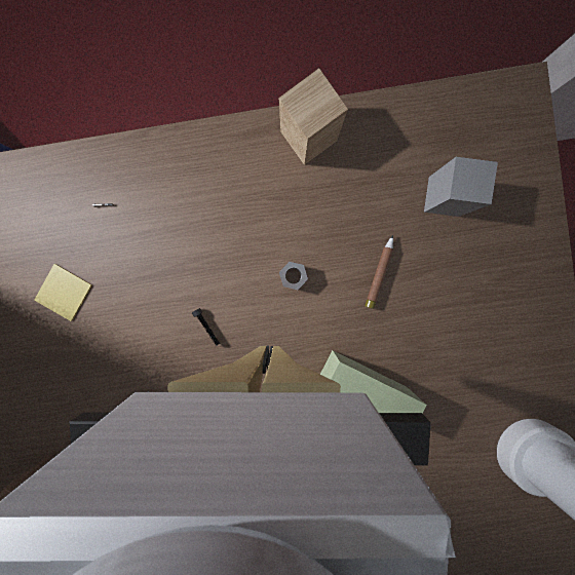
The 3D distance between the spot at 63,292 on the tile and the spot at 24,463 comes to 24.2 cm.
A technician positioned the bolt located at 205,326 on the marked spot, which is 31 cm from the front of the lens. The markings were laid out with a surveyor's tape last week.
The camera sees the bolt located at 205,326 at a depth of 31 cm.
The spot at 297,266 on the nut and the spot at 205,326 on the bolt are 15.4 cm apart.
